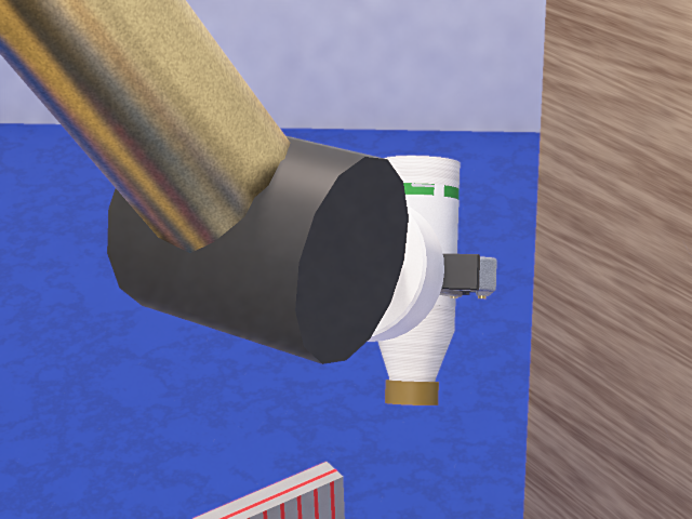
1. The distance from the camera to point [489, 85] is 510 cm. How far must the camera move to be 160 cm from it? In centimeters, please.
350 cm
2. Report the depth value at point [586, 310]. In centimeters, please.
~242.9 cm
